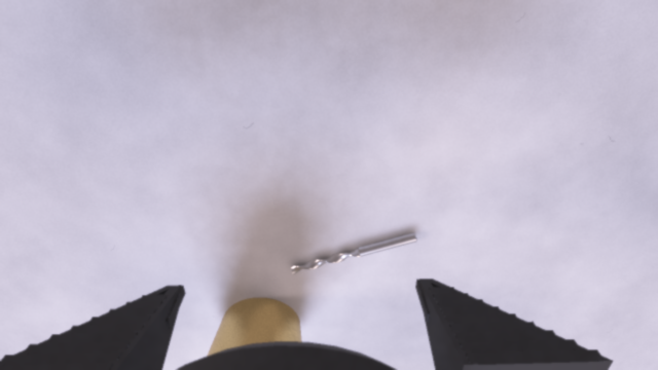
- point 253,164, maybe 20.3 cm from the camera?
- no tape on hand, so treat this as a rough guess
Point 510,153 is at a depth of 18.9 cm.
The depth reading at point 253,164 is 18.7 cm.
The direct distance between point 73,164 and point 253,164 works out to 9 cm.
